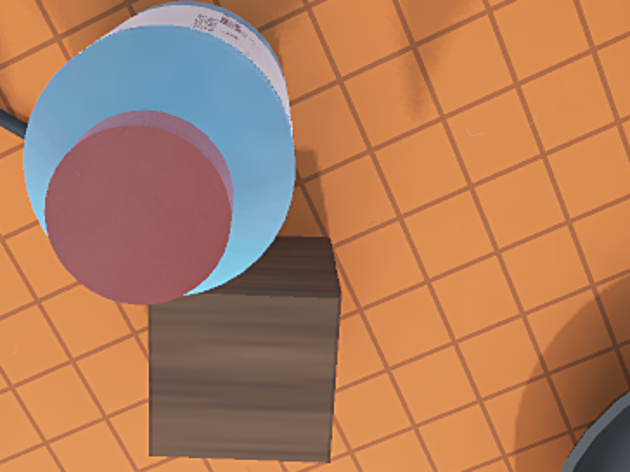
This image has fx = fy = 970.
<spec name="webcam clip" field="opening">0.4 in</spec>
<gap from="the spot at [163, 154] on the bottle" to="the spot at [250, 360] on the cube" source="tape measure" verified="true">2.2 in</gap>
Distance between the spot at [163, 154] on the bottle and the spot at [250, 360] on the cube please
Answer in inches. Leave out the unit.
2.2

